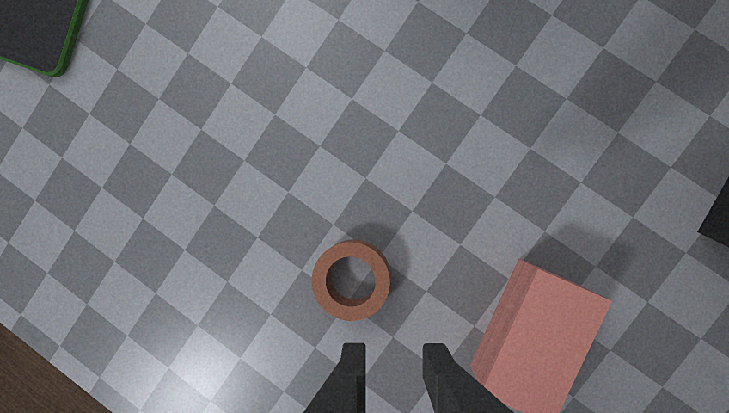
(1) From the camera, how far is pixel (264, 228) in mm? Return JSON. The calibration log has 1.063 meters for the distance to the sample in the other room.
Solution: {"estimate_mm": 287}
